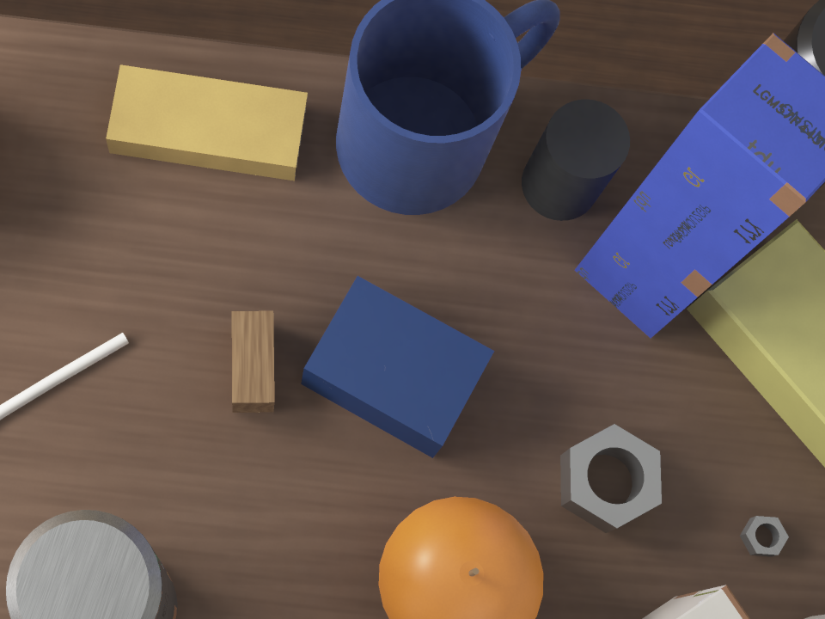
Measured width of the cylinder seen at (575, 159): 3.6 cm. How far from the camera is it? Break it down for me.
Physical span ≈ 3.6 cm (as stated)
Edge pixels: (541, 136), (607, 183)
Apparent span = √((607 − 541)² + (183 − 136)²) = 81 px
Focal length ≈ 1490 px
Depth = focal length × physical span / apparent span = 1490 × 3.6 / 81 = 66.2 cm
